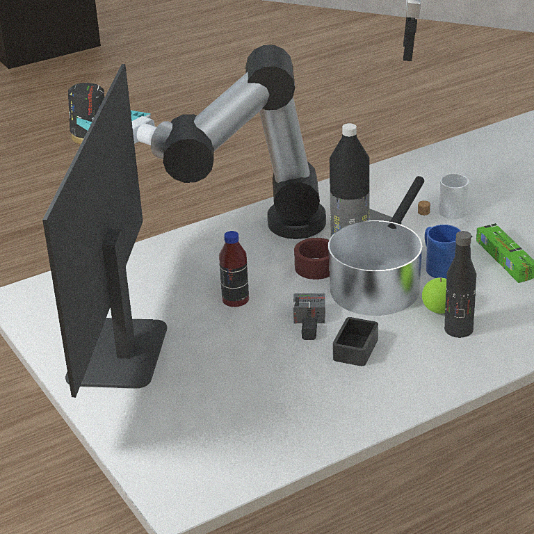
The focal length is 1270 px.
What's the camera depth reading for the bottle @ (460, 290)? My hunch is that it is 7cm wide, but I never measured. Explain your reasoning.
Physical span ~ 5.9 cm
Edges: (447, 283), (476, 285)
Apparent span = sqrt((476 - 447)**2 + (285 - 283)**2) = 29 px
Depth = focal length * physical span / apparent span = 1270 * 5.9 / 29 = 258.4 cm
